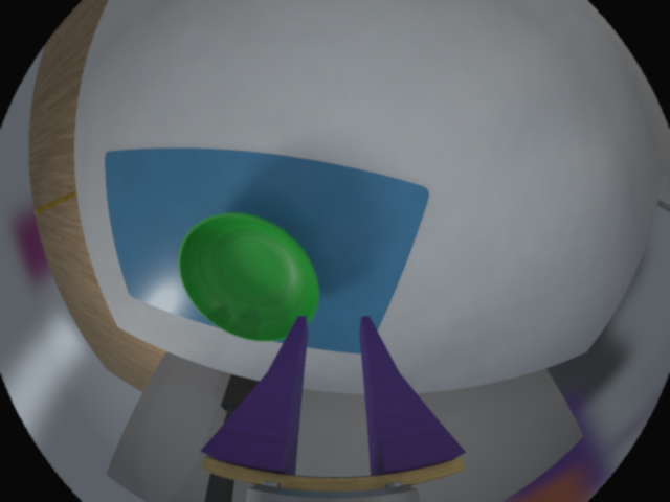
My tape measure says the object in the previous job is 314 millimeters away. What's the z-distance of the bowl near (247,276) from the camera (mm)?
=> About 241 millimeters
